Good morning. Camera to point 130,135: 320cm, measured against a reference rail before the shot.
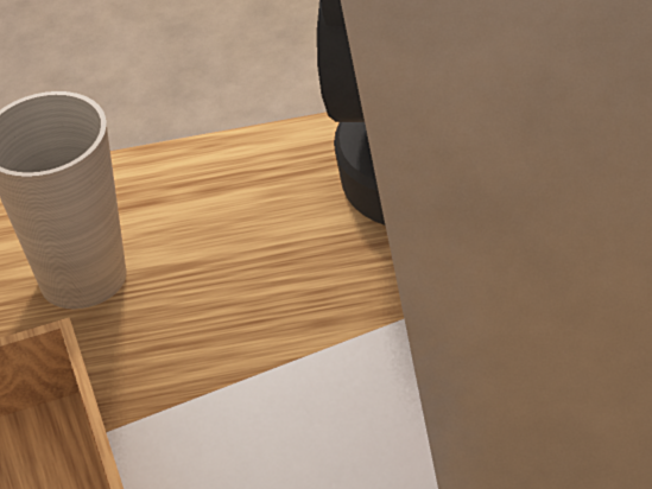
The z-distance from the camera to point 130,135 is 320cm.
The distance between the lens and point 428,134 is 137cm.
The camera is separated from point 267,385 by 171cm.
